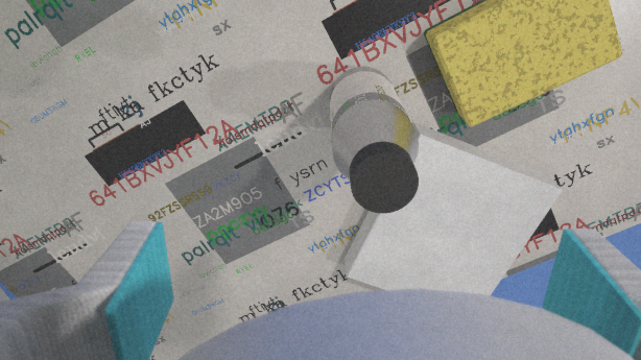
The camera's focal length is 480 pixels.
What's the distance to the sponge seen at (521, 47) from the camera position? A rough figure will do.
29 cm
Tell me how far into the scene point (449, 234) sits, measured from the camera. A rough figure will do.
35 cm
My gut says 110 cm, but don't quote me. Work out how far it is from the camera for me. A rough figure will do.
35 cm
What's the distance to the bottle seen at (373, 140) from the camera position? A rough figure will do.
22 cm
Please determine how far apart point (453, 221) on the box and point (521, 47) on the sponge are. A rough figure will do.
13 cm
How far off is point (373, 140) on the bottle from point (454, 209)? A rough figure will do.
14 cm
